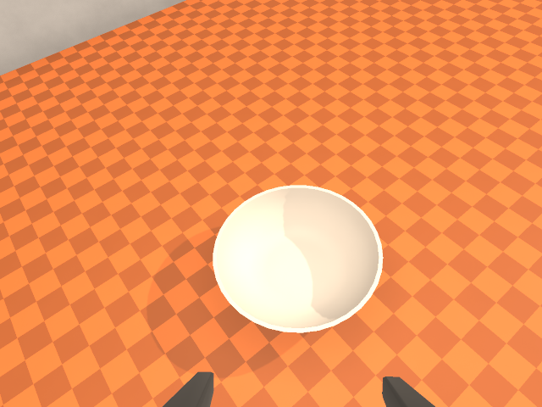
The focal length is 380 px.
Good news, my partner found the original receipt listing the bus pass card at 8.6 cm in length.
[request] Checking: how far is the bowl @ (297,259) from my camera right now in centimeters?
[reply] 32.7
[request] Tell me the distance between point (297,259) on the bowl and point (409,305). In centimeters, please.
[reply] 9.5
